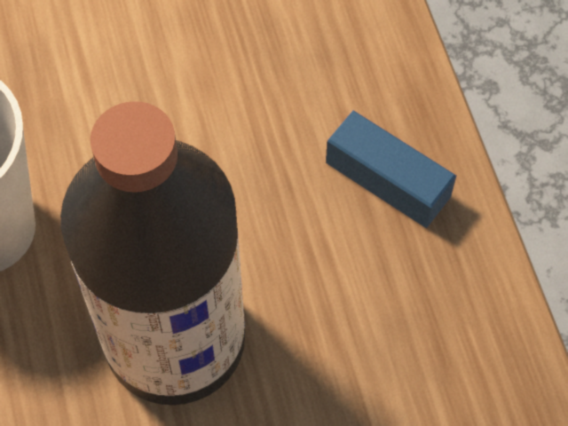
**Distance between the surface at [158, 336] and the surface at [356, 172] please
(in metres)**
approximately 0.171 m

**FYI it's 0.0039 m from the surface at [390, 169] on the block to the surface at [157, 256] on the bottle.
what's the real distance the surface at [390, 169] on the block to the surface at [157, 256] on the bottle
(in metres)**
About 0.194 m, going by the photo. Is 0.0039 m a typo?

